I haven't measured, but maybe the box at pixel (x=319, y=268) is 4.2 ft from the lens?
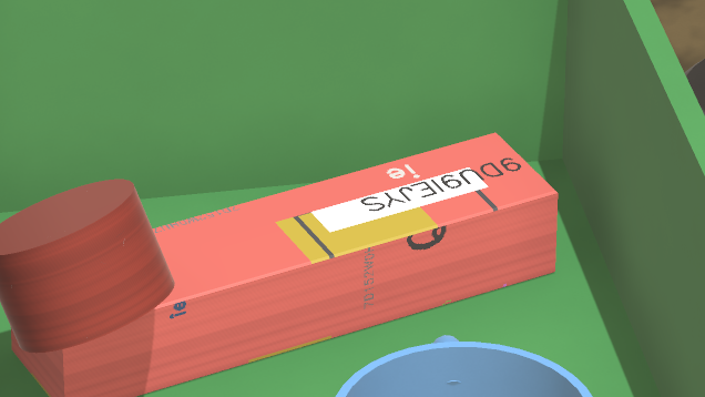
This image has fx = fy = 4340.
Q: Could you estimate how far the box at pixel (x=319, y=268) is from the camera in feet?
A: Approx. 5 ft.
